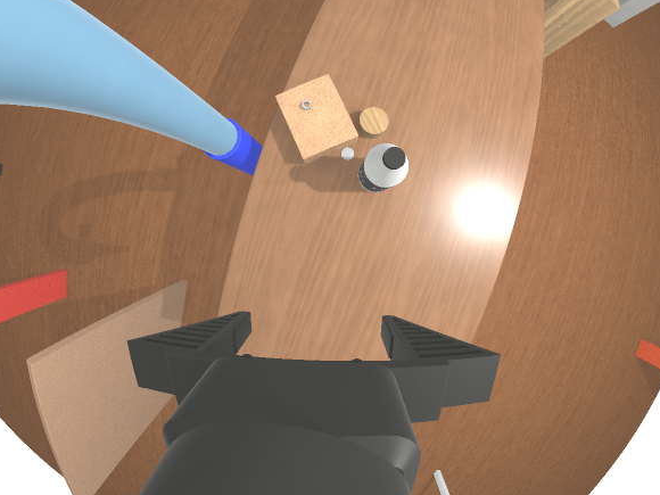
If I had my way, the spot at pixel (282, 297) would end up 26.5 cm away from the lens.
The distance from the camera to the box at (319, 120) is 50.7 cm.
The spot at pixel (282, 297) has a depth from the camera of 60.3 cm.
